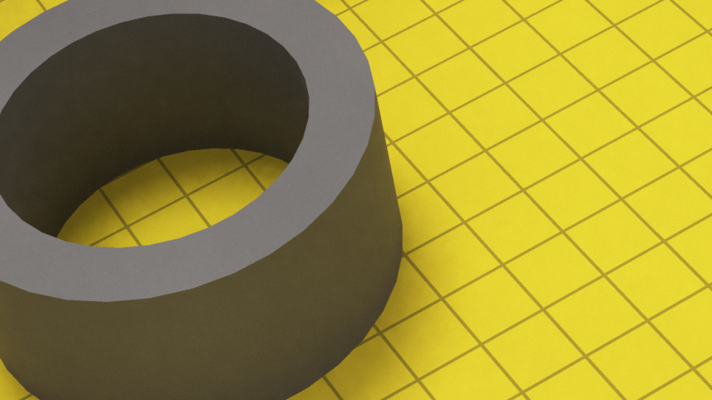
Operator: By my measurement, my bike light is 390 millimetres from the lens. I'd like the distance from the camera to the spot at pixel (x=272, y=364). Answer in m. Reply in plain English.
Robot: The scene depth at the spot at pixel (x=272, y=364) is 0.451 meters.
